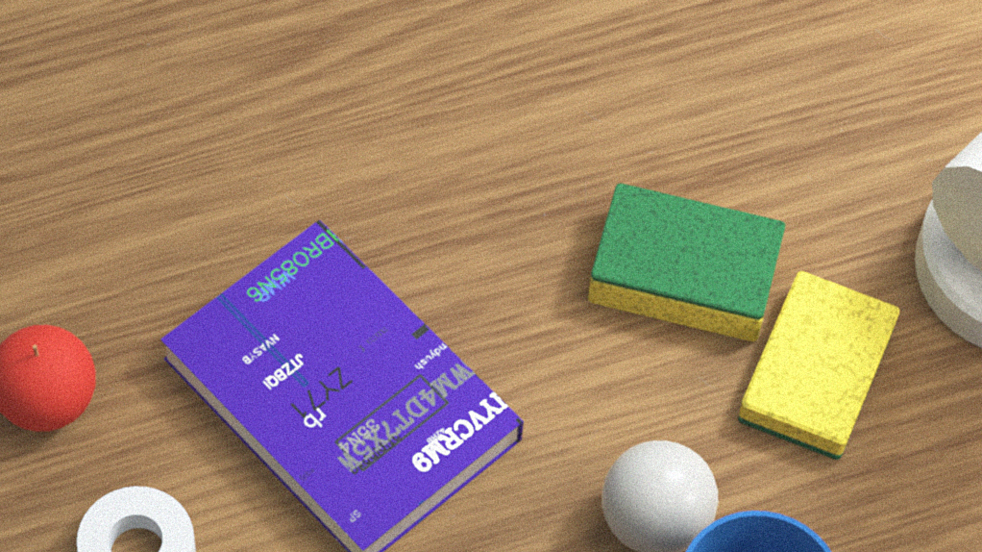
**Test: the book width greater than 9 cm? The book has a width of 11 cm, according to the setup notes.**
Yes

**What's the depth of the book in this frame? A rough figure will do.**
Around 144 cm

